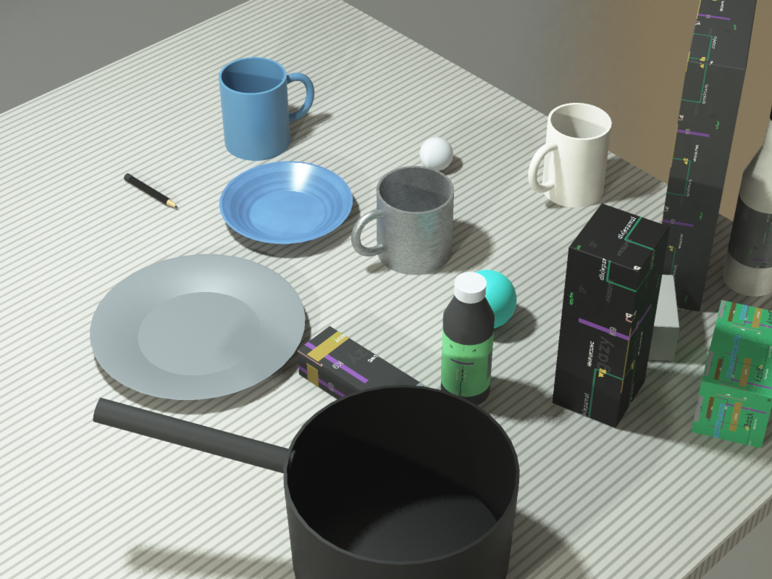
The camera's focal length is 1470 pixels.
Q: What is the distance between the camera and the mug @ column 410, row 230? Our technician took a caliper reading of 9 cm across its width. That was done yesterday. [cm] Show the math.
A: Physical size ~ 9.0 cm, as given
Opposite edges: (376, 201), (452, 238)
Apparent size = sqrt((452 - 376)**2 + (238 - 201)**2) = 85 px
Depth = focal length * physical size / apparent size = 1470 * 9.0 / 85 = 155.6 cm
